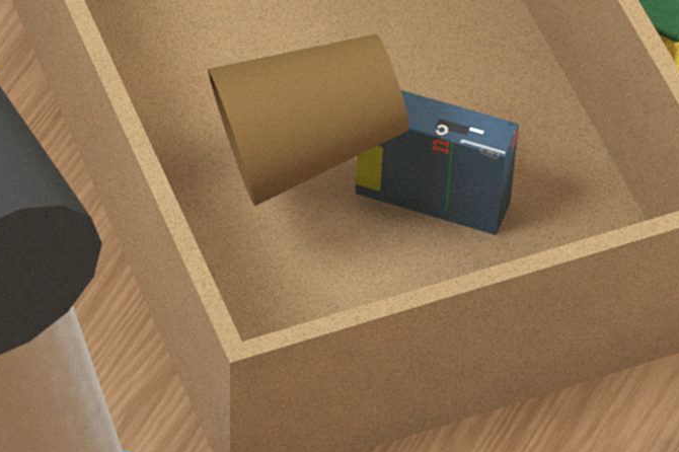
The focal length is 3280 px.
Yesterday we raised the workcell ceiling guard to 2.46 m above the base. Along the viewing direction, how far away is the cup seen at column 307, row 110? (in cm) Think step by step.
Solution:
Physical span ≈ 6.7 cm
Edges: (293, 51), (332, 167)
Apparent span = √((332 - 293)² + (167 - 51)²) = 122 px
Depth = focal length · physical span / apparent span = 3280 · 6.7 / 122 = 180.1 cm
